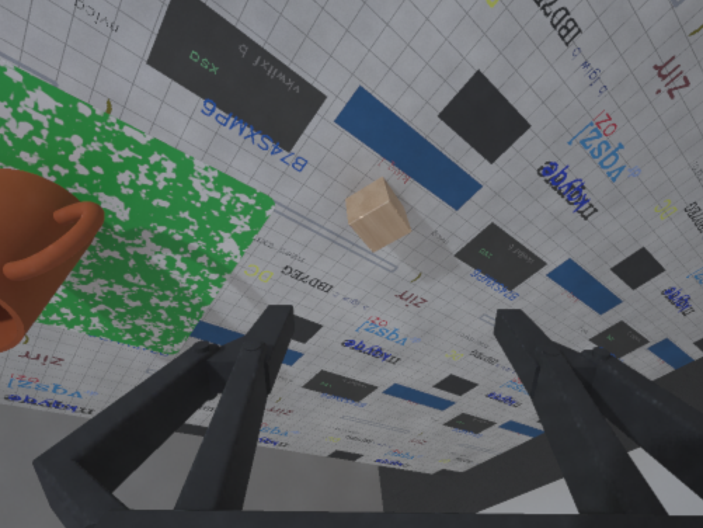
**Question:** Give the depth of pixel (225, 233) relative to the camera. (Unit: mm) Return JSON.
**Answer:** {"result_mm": 270}

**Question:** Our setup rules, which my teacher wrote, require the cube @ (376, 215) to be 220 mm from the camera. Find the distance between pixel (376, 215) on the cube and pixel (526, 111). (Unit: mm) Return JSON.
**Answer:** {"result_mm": 117}

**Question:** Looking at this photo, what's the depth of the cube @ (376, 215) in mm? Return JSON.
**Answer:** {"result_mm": 231}

